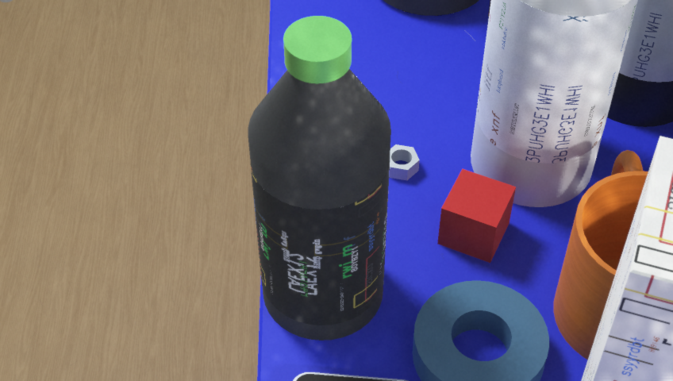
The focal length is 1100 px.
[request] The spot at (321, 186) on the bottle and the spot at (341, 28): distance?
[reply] ~0.073 m
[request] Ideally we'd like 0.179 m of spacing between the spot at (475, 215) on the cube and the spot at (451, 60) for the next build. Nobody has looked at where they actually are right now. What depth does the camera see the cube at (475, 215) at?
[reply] ~0.619 m
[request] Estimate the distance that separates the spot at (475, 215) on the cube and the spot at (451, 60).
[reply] ~0.166 m
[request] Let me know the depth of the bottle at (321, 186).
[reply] ~0.506 m
